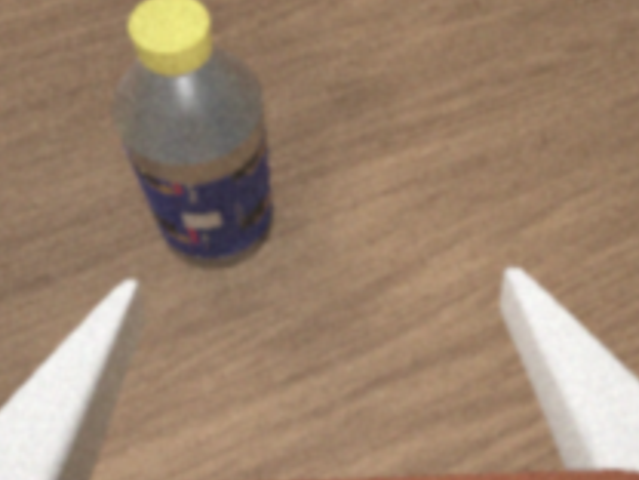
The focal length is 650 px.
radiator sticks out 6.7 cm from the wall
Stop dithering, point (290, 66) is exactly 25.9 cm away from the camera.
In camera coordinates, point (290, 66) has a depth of 25.9 cm.
